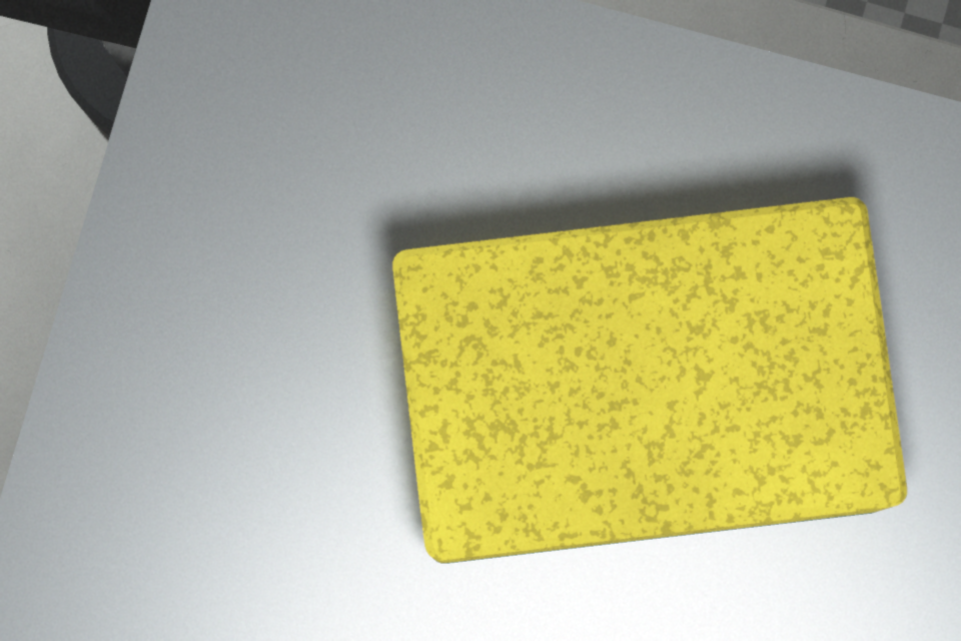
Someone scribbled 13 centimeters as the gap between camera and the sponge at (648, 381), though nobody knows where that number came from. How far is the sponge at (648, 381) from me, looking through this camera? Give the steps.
Actual size ~ 10.9 cm
Opposite edges: (409, 409), (887, 352)
Apparent size = sqrt((887 - 409)**2 + (409 - 352)**2) = 481 px
Focal length ~ 2250 px
Distance from the camera = focal length * actual size / apparent size = 2250 * 10.9 / 481 = 51.0 cm
